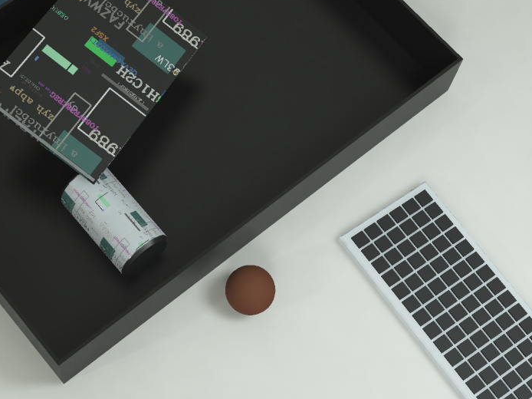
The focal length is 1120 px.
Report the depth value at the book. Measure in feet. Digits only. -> 4.2
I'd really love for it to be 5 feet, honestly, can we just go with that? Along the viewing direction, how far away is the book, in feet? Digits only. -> 4.2
